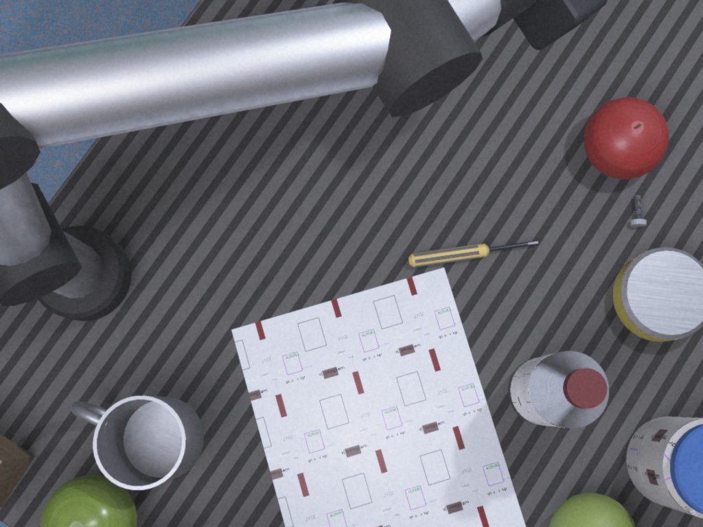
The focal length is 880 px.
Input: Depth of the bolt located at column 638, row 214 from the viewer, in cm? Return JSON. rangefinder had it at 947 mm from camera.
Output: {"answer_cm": 94.7}
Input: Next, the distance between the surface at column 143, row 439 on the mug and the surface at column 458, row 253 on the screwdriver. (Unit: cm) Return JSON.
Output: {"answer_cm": 38.6}
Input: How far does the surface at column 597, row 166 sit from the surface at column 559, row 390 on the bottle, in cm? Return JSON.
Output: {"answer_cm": 27.8}
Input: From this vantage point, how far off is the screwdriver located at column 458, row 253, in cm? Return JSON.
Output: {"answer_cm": 93.7}
